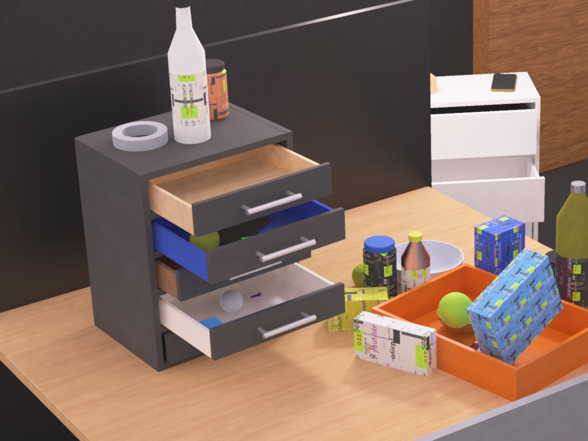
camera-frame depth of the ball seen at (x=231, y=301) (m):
3.3
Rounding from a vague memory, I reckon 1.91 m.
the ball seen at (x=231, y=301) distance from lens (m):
3.3
